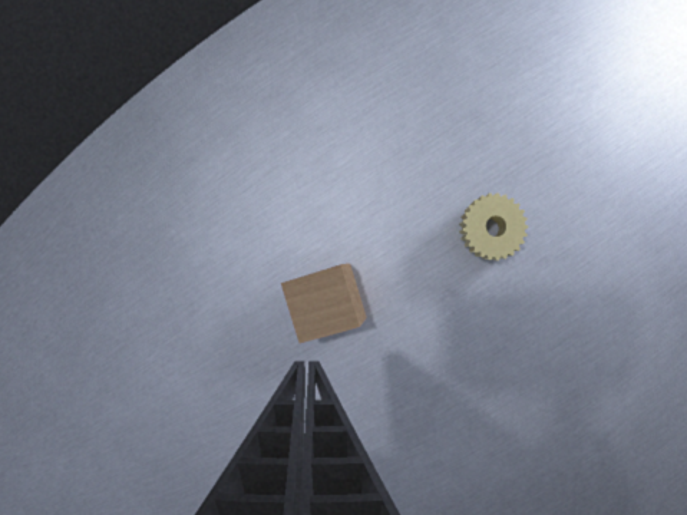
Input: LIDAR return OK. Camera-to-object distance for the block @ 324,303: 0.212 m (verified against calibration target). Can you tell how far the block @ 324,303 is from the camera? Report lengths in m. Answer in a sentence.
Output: Along the camera's viewing axis, the block @ 324,303 is 0.212 m out.
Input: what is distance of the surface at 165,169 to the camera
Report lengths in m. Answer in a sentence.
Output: The z-distance from the camera to the surface at 165,169 is 0.258 m.
